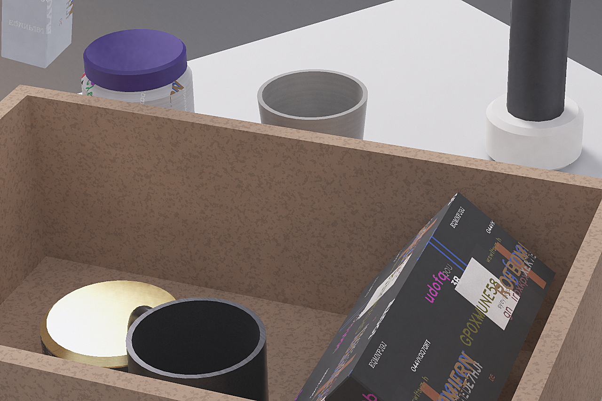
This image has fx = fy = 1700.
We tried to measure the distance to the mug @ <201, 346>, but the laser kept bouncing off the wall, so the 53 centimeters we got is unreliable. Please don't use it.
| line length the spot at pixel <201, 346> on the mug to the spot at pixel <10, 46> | 42.5 centimeters |
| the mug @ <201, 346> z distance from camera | 90.5 centimeters |
